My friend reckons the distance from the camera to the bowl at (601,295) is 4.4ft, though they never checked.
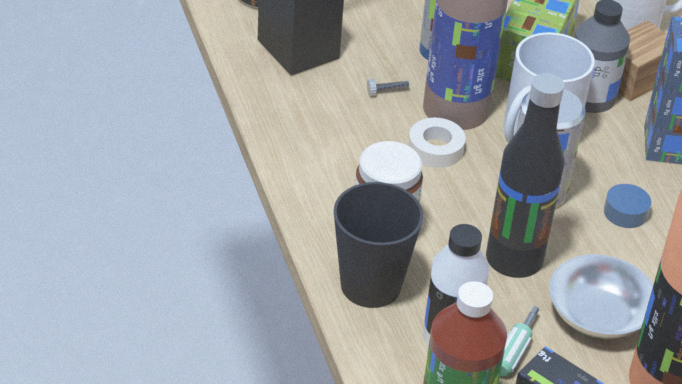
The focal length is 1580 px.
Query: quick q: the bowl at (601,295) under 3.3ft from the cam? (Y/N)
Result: N.
